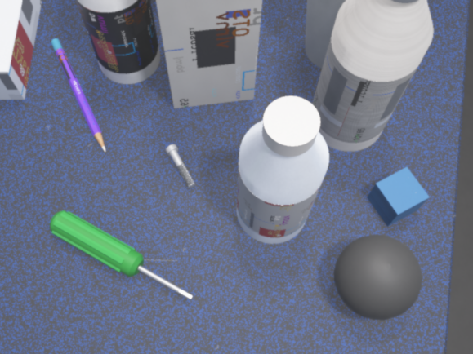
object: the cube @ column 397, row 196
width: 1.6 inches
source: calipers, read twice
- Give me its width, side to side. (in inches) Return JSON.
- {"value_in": 1.6}
